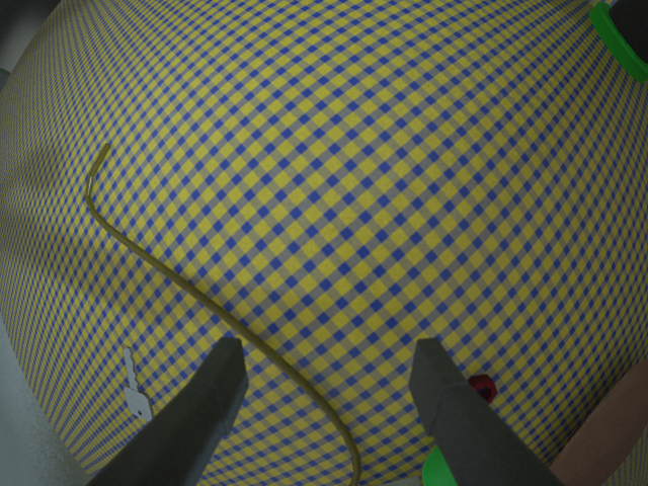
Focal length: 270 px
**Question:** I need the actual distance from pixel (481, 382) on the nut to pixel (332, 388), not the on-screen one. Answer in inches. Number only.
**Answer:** 2.8

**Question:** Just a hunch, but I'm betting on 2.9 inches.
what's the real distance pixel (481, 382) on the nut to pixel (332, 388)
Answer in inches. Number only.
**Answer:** 2.8

